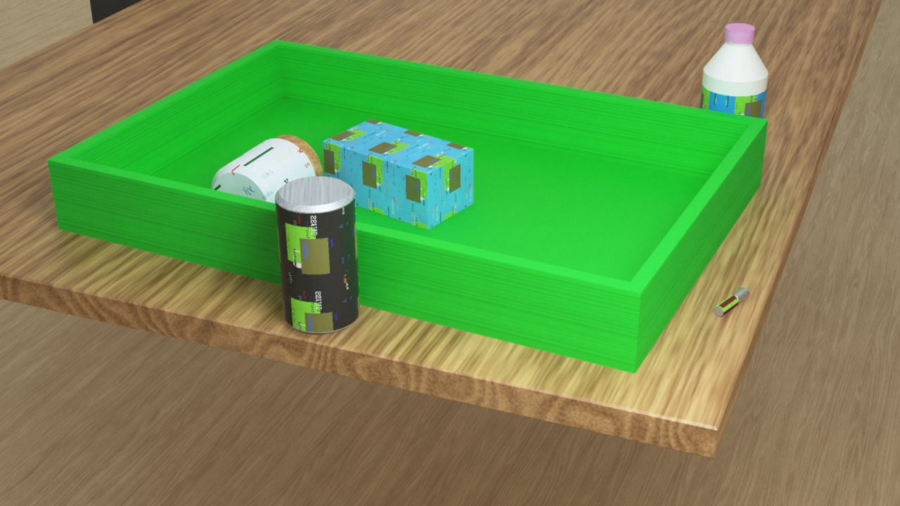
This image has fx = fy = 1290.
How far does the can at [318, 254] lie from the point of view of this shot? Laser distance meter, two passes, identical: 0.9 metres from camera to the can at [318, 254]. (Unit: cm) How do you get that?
Distance from the camera = 90.0 cm (your figure)
Answer: 90.0 cm
